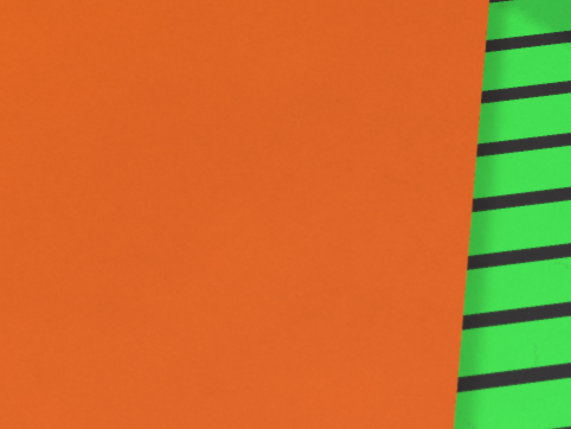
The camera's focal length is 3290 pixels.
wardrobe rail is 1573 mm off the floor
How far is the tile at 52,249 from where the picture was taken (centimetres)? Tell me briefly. It's about 40.1cm away.
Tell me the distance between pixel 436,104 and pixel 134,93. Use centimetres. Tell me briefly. About 3.9cm.
